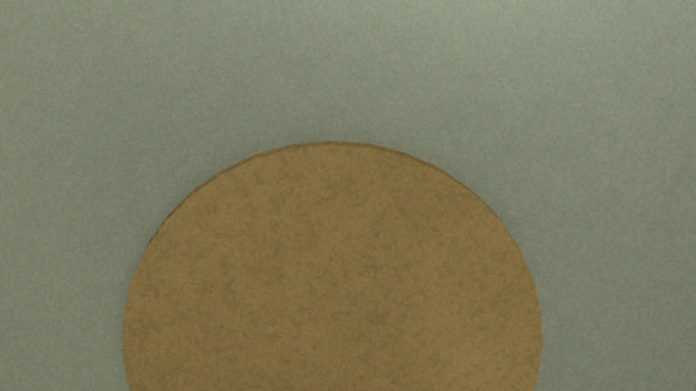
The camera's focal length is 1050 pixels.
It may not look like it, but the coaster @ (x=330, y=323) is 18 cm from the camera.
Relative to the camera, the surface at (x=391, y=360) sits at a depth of 18 cm.
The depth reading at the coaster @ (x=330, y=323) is 18 cm.
